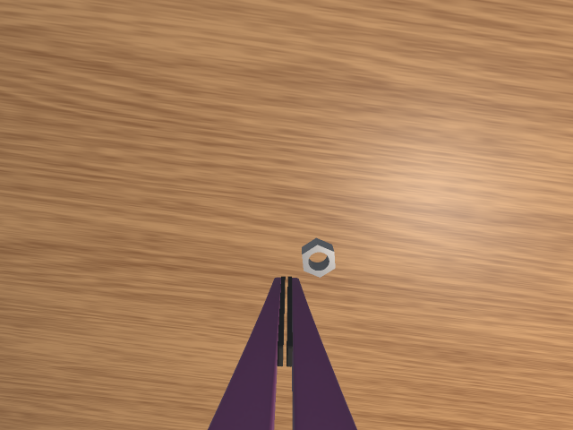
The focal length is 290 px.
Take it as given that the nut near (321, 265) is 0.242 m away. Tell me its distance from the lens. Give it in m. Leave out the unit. 0.242
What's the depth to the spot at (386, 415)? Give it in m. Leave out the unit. 0.31
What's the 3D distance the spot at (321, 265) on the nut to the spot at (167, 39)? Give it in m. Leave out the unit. 0.198
